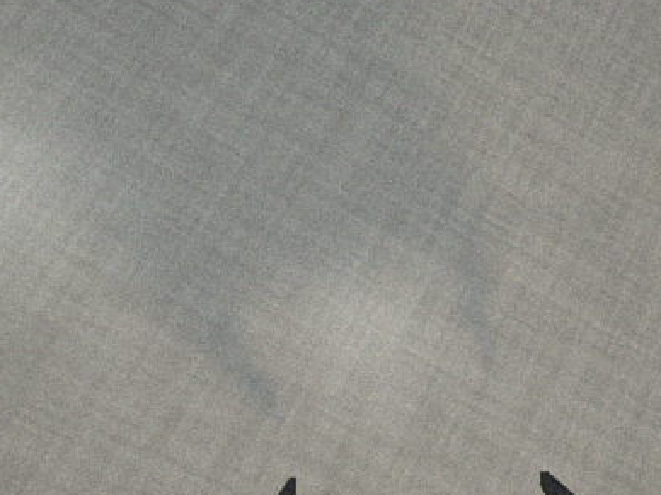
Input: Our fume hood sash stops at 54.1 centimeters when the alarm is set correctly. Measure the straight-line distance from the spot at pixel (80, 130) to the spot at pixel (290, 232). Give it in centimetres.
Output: 8.5 centimeters
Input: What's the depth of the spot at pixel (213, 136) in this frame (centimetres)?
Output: 20.4 centimeters
